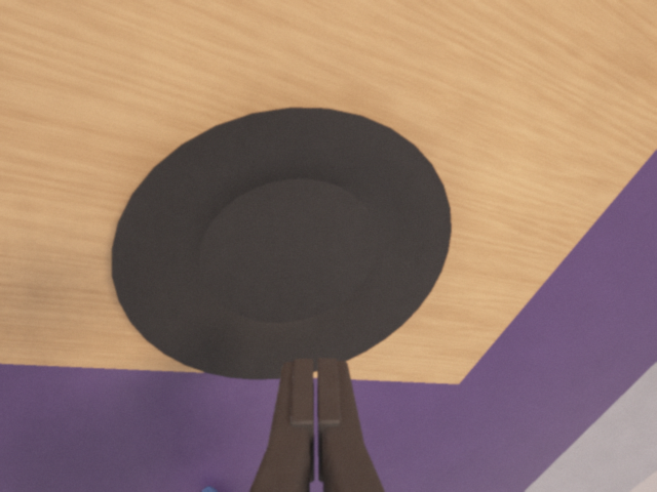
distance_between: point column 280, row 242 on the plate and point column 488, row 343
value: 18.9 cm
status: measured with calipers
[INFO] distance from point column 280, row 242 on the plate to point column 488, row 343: 18.9 cm
